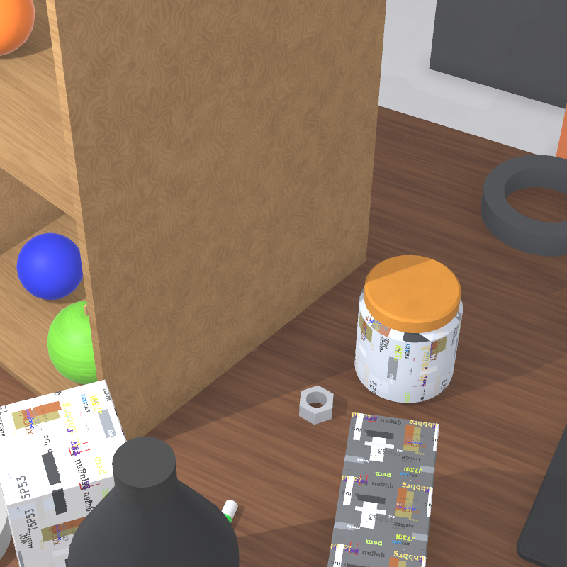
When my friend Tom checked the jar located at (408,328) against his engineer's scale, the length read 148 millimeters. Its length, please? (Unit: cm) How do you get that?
Actual size = 14.8 cm (given)
Answer: 14.8 cm
